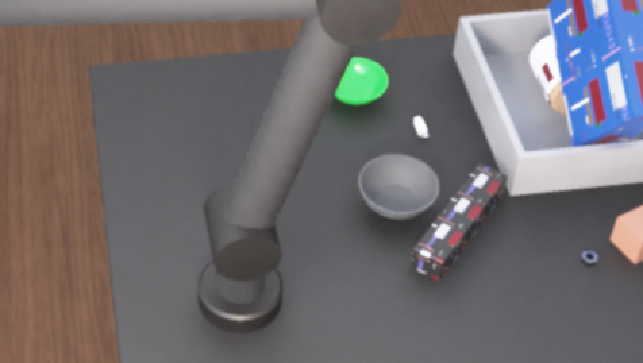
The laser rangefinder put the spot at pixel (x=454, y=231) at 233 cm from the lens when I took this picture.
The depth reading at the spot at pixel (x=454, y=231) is 233 cm.
